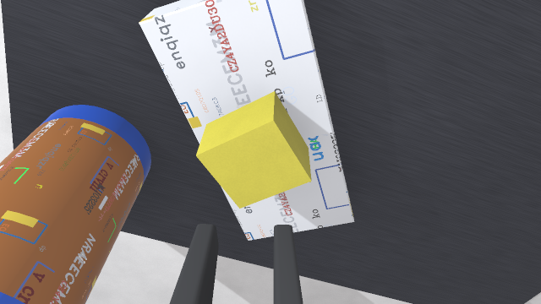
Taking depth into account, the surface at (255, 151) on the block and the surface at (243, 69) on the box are 3.9 centimetres apart.
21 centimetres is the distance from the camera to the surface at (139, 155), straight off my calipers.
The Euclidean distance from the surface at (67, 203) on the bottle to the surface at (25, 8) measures 10.1 centimetres.
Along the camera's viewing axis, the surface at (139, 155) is 21 centimetres out.
